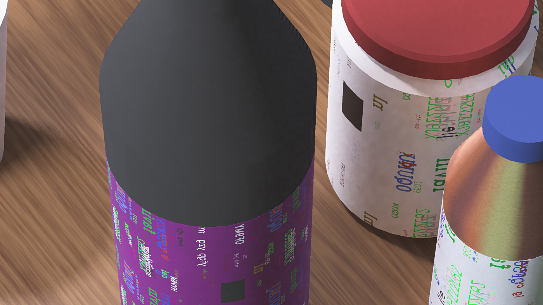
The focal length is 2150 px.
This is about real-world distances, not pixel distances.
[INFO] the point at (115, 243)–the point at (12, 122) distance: 161mm
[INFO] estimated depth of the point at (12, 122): 961mm
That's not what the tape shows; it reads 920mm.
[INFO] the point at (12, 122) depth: 920mm
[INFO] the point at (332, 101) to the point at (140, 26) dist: 185mm
